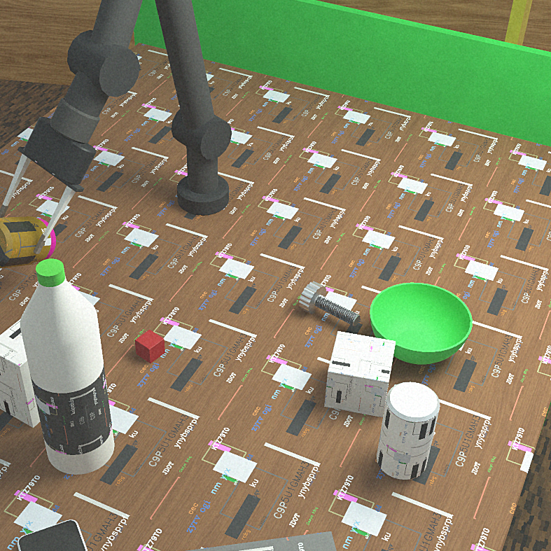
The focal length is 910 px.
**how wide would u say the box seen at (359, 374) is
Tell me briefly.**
It measures about 82 millimeters.

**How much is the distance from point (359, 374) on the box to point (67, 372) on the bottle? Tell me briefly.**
393 millimeters or so.

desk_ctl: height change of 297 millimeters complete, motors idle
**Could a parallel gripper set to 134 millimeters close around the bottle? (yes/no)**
Yes

